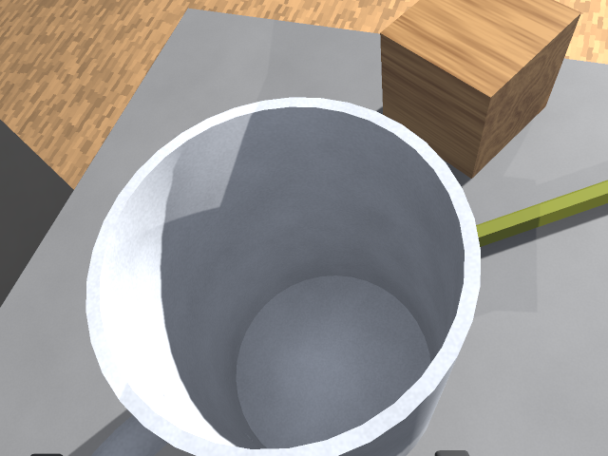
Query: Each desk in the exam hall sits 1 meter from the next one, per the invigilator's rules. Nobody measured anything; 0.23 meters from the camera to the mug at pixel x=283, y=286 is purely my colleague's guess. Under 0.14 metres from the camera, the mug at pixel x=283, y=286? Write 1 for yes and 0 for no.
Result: 0
